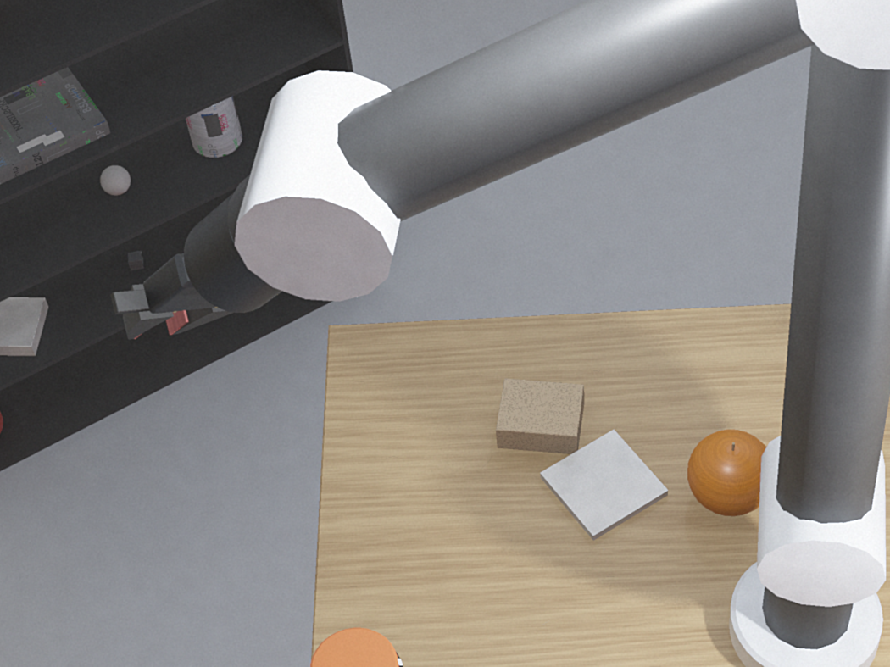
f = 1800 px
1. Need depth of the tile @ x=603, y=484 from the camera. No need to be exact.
roughly 1.7 meters
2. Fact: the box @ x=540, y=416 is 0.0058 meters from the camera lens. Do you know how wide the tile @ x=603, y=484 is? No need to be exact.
roughly 0.1 meters
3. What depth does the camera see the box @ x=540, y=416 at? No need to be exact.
Roughly 1.7 meters. The 0.0058 meters figure must have the wrong number or unit.
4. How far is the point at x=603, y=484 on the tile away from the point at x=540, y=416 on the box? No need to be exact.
roughly 0.1 meters
